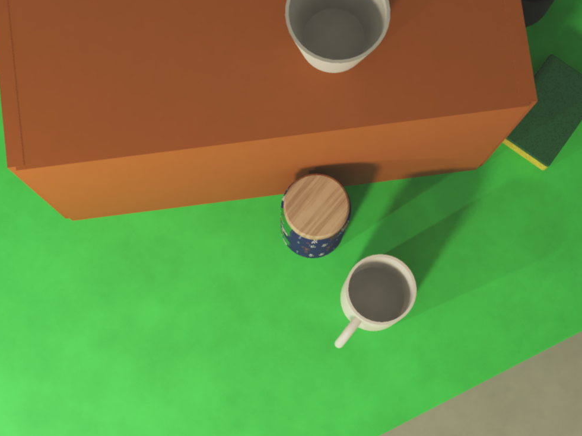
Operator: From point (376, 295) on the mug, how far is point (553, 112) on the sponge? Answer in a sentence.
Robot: From point (376, 295) on the mug to point (553, 112) on the sponge it is 29.5 cm.
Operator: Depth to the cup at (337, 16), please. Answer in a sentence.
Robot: Along the camera's viewing axis, the cup at (337, 16) is 110.4 cm out.
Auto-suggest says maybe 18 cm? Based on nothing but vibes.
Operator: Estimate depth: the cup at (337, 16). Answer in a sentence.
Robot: The z-distance from the camera to the cup at (337, 16) is 110.4 cm.
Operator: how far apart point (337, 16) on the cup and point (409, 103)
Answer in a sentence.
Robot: Point (337, 16) on the cup and point (409, 103) are 10.6 cm apart.
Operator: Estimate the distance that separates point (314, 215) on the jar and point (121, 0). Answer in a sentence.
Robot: The segment joining point (314, 215) on the jar and point (121, 0) has a length of 29.8 cm.
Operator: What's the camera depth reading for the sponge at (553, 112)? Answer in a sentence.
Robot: Seen from the camera, the sponge at (553, 112) lies at a depth of 137.8 cm.
